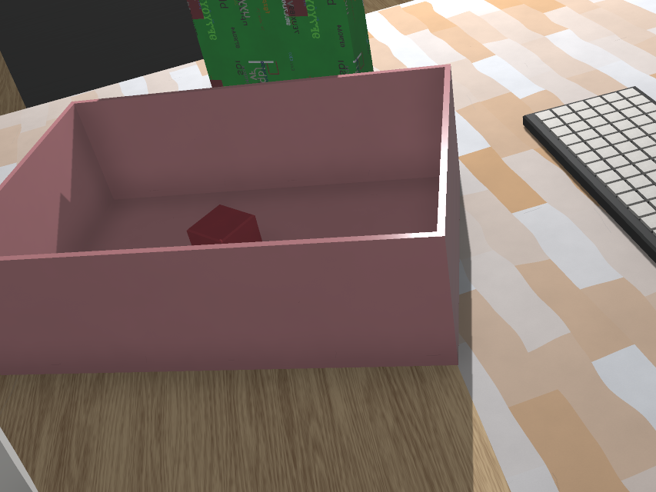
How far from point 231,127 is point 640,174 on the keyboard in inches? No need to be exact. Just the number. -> 15
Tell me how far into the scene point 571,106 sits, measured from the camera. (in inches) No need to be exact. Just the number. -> 32
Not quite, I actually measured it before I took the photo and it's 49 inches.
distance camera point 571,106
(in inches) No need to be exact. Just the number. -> 49
